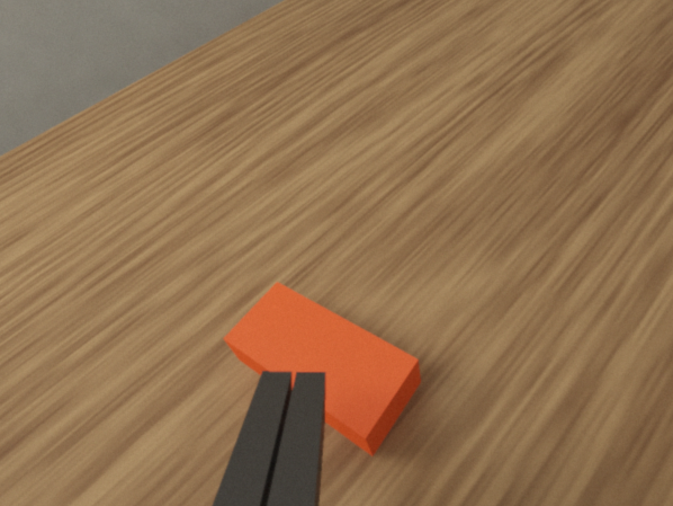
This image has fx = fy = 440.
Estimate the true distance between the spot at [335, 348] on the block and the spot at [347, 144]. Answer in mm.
Straight-line distance, the spot at [335, 348] on the block to the spot at [347, 144]: 121 millimetres.
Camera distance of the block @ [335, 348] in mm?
Measured from the camera, the block @ [335, 348] is 129 millimetres away.
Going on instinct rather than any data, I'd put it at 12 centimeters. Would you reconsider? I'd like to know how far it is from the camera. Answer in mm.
Seen from the camera, the block @ [335, 348] lies at a depth of 129 millimetres.
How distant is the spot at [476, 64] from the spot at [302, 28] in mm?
The spot at [302, 28] and the spot at [476, 64] are 143 millimetres apart.
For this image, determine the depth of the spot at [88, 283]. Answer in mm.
The camera sees the spot at [88, 283] at a depth of 189 millimetres.
